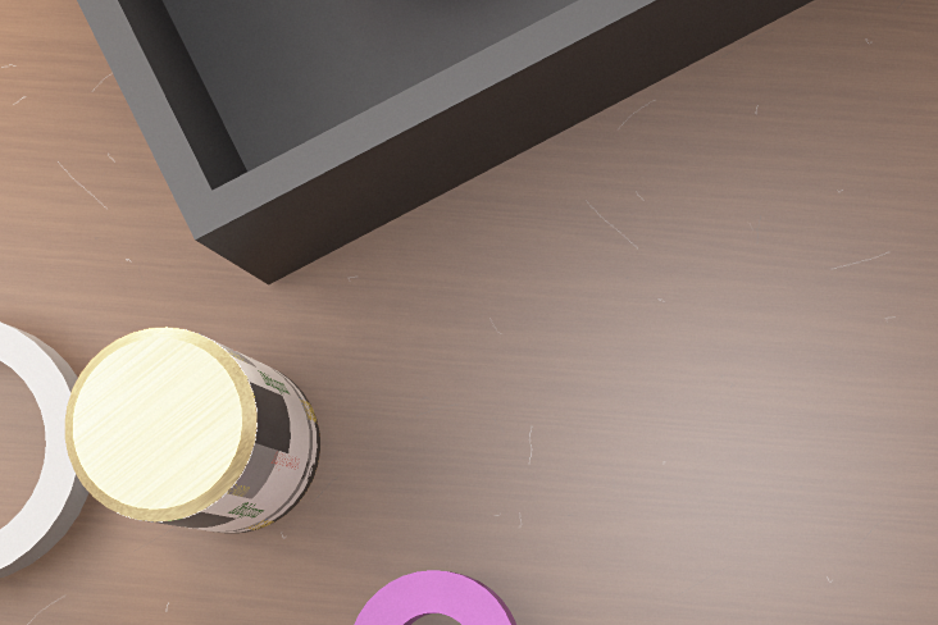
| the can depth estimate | 88.1 cm |
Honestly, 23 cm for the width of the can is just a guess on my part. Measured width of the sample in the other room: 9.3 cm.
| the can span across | 6.3 cm |
